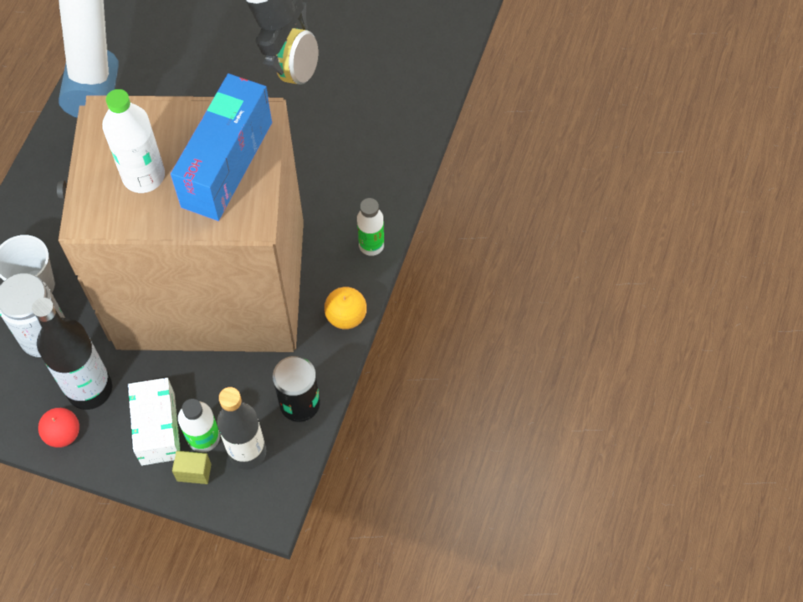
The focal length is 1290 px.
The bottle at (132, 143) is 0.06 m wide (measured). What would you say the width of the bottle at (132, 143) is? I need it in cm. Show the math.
Actual span = 6.0 cm (given)
No estimate is needed, so the answer is 6.0 cm.
